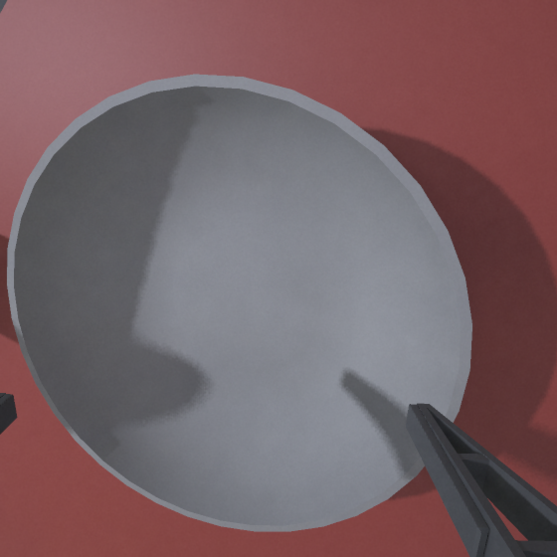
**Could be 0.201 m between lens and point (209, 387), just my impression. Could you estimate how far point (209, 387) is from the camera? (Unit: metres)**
0.184

